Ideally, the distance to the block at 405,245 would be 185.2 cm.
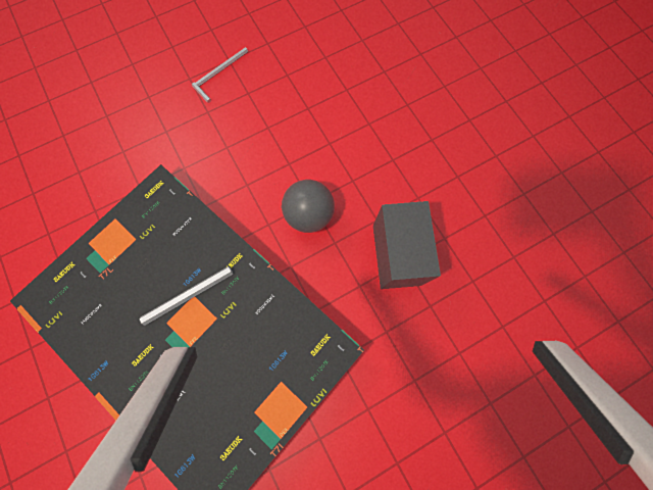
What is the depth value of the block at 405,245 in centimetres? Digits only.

24.7

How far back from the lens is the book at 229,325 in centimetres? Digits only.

26

